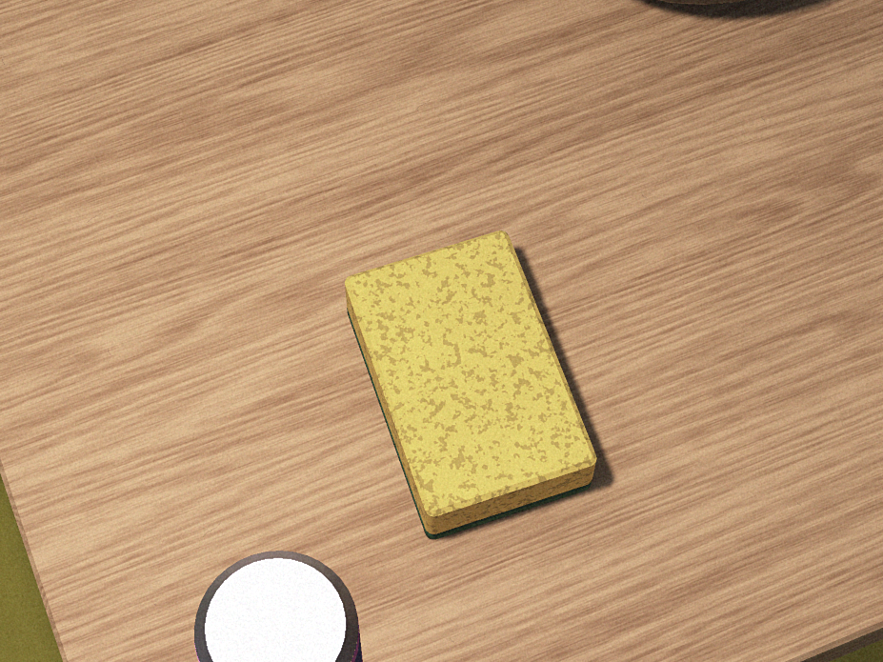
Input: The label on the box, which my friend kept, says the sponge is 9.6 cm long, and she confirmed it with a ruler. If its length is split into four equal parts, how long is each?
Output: 2.4 cm
